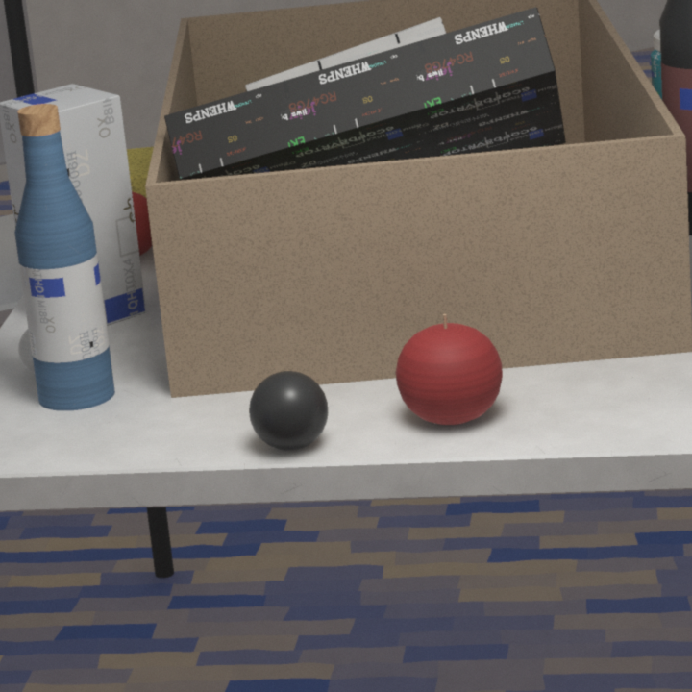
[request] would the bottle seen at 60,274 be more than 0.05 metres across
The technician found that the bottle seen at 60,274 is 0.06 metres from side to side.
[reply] yes
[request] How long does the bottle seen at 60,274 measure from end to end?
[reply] The overall length of the bottle seen at 60,274 works out to 0.24 metres.
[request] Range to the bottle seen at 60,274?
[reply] The camera is separated from the bottle seen at 60,274 by 1.71 metres.
